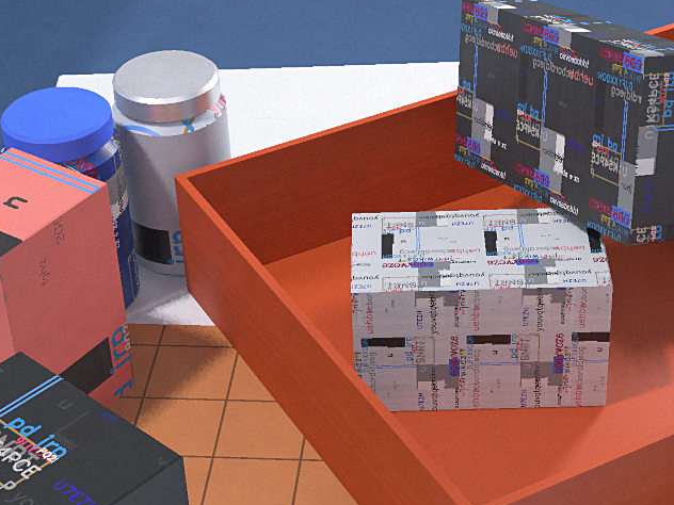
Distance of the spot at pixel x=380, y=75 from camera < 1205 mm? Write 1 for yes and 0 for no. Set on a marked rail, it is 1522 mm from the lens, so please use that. 0
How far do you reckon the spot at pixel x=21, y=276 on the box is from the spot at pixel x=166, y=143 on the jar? 199 mm
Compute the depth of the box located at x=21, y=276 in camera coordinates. 1043 mm
